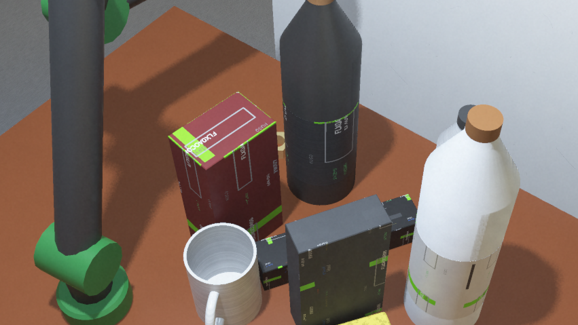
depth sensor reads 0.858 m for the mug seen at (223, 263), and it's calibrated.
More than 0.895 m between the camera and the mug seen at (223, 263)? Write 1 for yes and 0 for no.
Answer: 0
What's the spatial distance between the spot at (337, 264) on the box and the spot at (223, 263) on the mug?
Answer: 0.172 m
